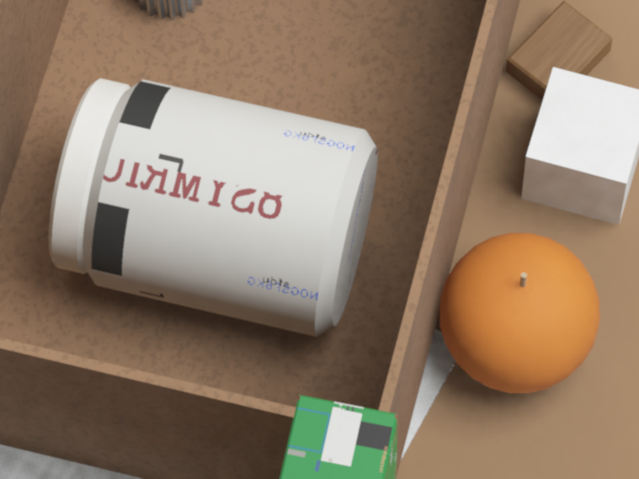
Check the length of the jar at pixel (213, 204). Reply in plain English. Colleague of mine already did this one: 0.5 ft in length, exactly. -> Along its longest axis, the jar at pixel (213, 204) measures 0.5 ft.
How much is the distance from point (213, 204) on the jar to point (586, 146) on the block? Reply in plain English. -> The direct distance between point (213, 204) on the jar and point (586, 146) on the block works out to 0.6 ft.
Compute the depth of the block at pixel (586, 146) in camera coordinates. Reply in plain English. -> Seen from the camera, the block at pixel (586, 146) lies at a depth of 5 ft.
